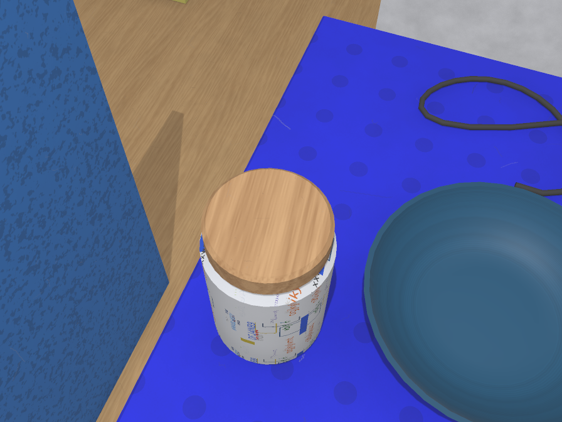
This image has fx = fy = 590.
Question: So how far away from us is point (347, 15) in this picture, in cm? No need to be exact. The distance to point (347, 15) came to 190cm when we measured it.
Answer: 190

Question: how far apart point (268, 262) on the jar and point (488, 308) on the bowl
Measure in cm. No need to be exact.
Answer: 20

